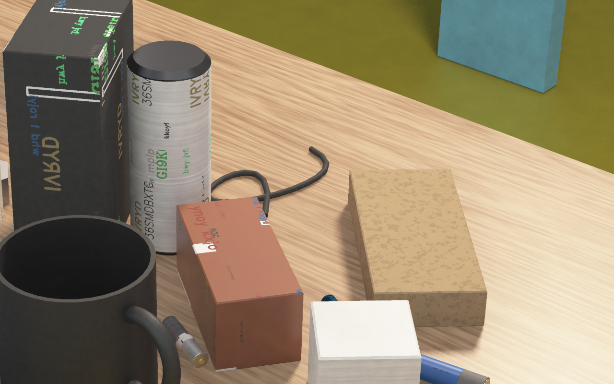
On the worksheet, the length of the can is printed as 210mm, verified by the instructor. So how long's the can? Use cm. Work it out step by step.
Physical span = 21.0 cm (your figure)
There's nothing to calculate: the length is 21.0 cm.
